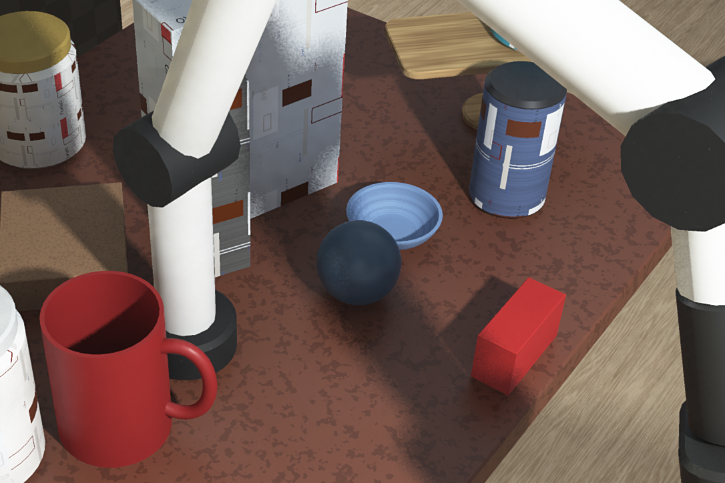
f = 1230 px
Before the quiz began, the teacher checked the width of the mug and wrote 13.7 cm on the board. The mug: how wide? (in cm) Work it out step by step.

Physical span = 13.7 cm (given)
Answer: 13.7 cm
